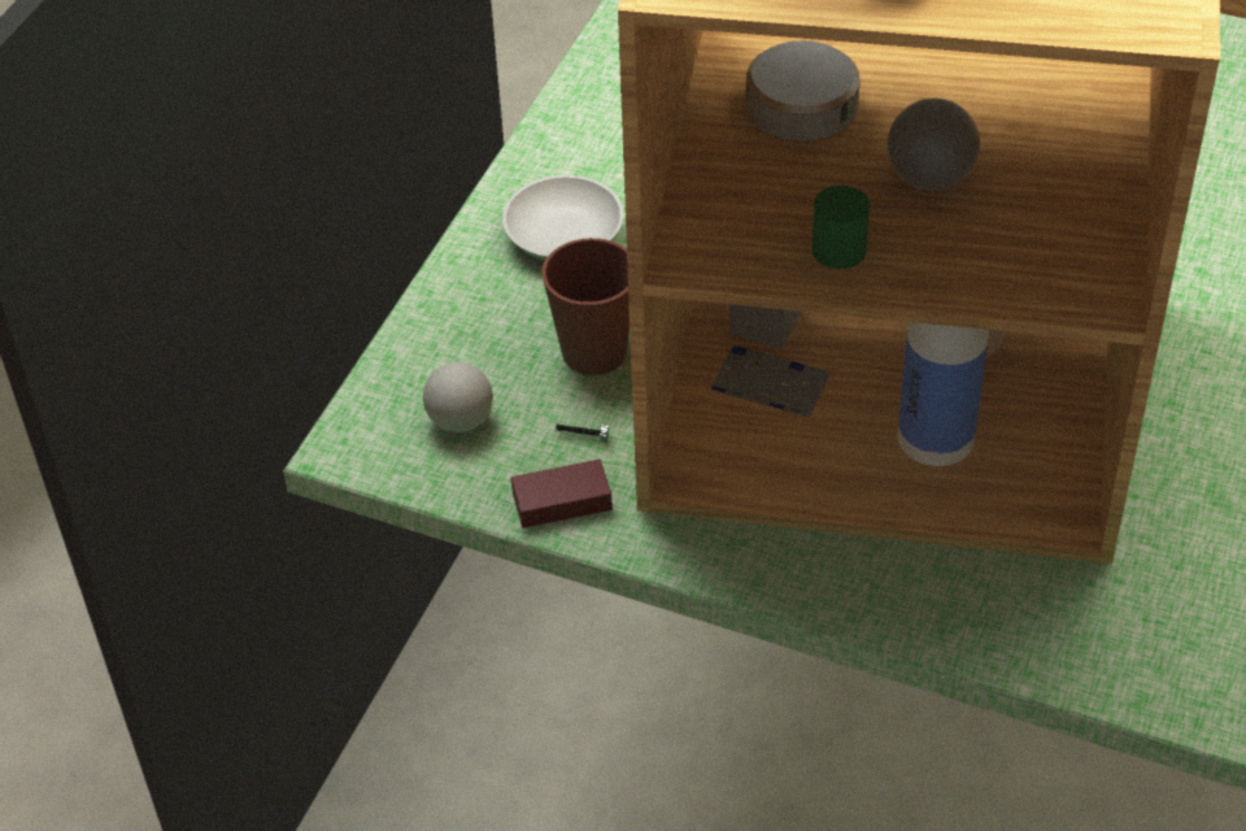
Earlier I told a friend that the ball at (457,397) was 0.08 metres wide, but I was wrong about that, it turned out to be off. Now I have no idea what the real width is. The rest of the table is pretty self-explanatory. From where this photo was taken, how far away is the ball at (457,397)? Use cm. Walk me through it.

Actual span ~ 5.5 cm
Endpoints: (423, 397), (492, 397)
Span in the image = 492 - 423 = 69 px
Focal length ~ 2220 px
Distance from the camera = focal length * actual span / span in the image = 2220 * 5.5 / 69 = 177.0 cm
